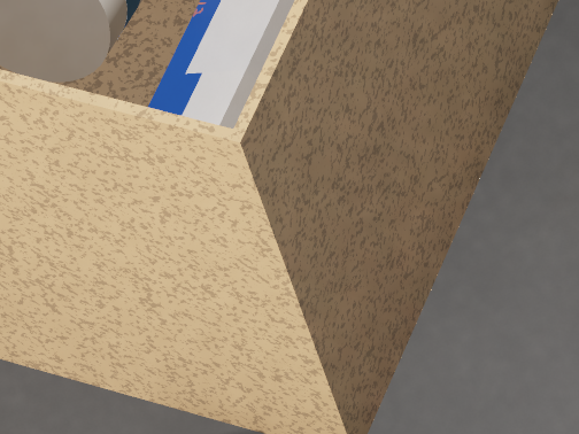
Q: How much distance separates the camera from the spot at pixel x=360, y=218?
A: Roughly 1.5 m.
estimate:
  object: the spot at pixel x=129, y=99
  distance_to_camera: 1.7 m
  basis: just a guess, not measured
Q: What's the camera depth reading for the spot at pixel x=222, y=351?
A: Roughly 1.5 m.
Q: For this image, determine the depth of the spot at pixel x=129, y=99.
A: Roughly 1.6 m.
